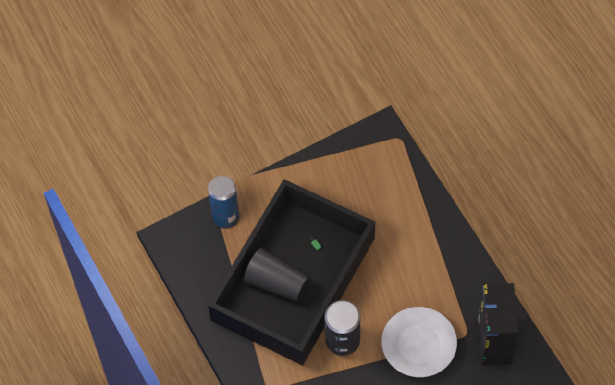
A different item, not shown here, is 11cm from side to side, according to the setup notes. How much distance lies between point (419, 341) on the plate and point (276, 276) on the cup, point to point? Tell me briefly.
Roughly 30cm in a straight line.
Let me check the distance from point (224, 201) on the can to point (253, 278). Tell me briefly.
approx 16cm
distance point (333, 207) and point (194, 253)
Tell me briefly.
It's about 29cm.
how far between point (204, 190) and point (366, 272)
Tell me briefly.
approx 94cm
